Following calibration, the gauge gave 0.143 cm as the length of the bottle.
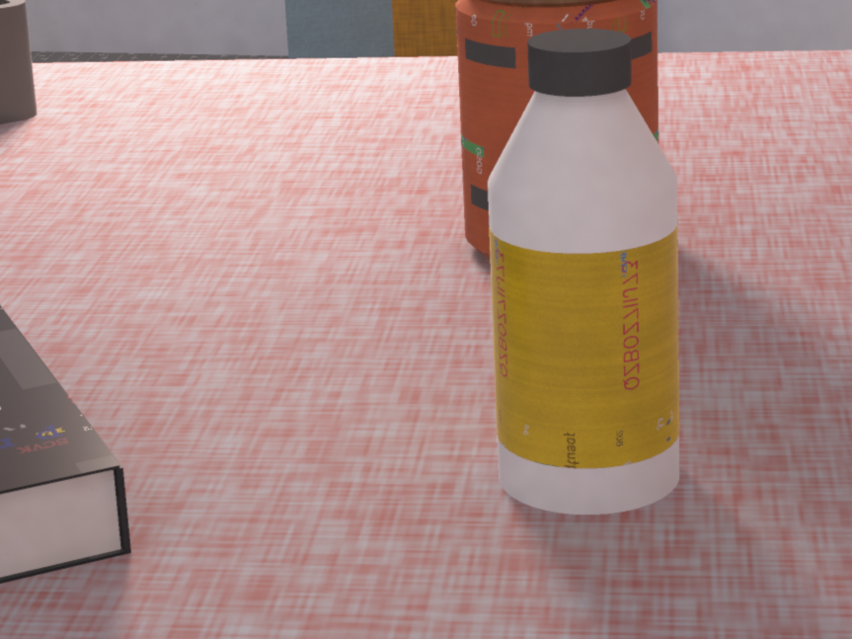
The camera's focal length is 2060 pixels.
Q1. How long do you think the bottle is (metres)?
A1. About 0.143m, going by the photo. Is 0.143 cm a typo?

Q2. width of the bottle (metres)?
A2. 0.055m.

